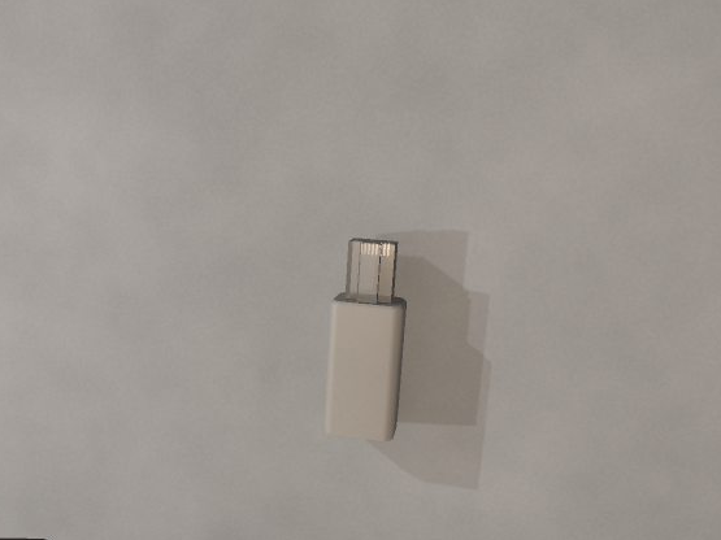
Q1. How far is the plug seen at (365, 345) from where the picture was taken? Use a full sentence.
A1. The plug seen at (365, 345) sits 16 cm from the camera.

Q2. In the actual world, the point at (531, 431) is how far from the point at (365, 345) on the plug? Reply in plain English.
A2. Straight-line distance, the point at (365, 345) on the plug to the point at (531, 431): 5 cm.

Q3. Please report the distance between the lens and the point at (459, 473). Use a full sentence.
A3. The camera is separated from the point at (459, 473) by 17 cm.

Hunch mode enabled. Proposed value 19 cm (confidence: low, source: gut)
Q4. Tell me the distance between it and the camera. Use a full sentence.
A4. The point at (459, 473) sits 17 cm from the camera.

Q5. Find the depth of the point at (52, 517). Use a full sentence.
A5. The camera is separated from the point at (52, 517) by 20 cm.

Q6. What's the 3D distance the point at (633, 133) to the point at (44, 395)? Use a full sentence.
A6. The direct distance between the point at (633, 133) and the point at (44, 395) works out to 18 cm.

